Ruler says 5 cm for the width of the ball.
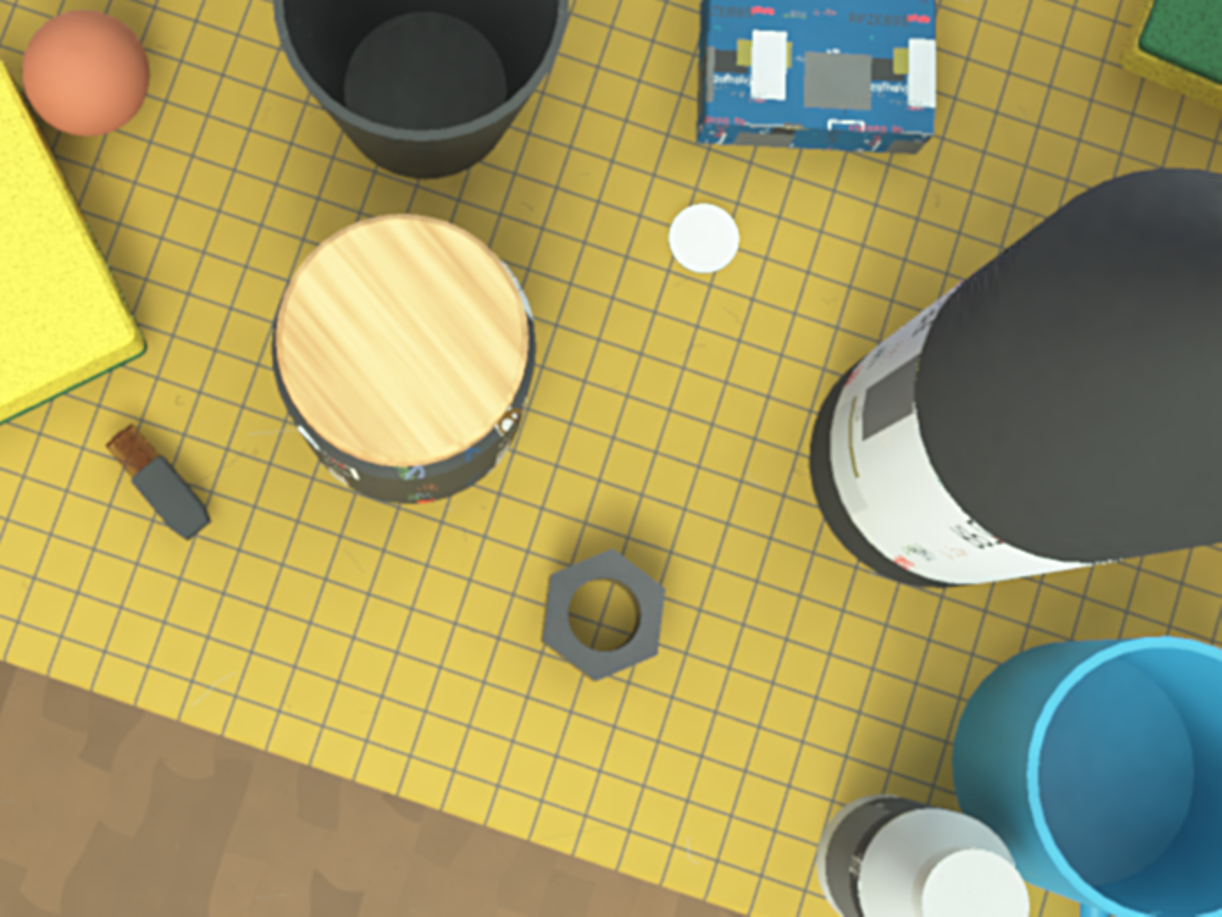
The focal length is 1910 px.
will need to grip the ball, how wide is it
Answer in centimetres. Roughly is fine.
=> 5 cm.
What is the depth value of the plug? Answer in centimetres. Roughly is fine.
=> 78 cm.
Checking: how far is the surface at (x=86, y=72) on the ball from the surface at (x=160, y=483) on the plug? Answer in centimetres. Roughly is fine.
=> 17 cm.
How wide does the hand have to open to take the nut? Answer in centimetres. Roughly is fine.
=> 5 cm.
